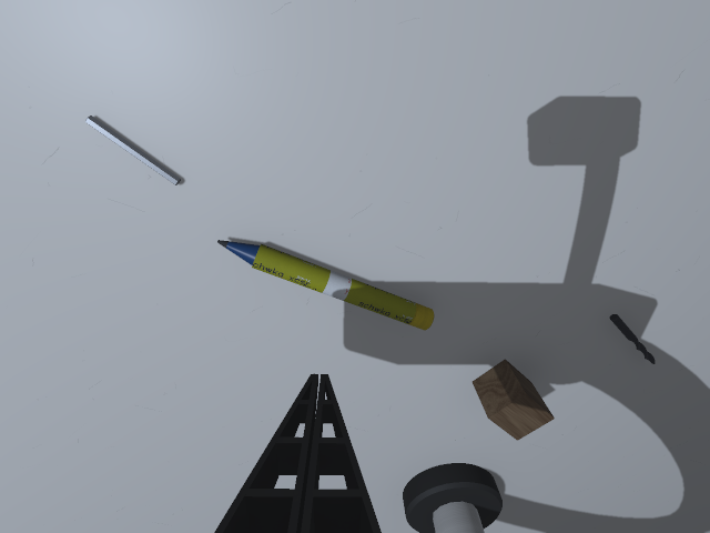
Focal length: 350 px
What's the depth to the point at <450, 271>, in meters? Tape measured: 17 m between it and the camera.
That 17 m doesn't fit this picture. I'd estimate 0.223 m.
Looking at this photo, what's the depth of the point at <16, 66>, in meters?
0.162 m
